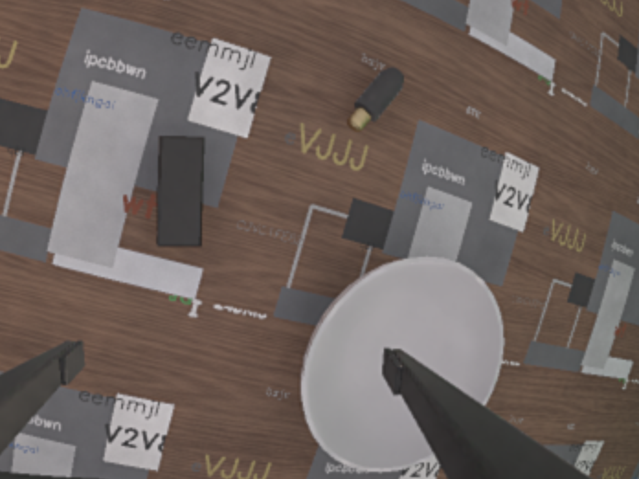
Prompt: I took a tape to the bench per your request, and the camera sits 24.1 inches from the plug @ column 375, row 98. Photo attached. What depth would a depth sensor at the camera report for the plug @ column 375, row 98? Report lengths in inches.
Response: 24.1 inches

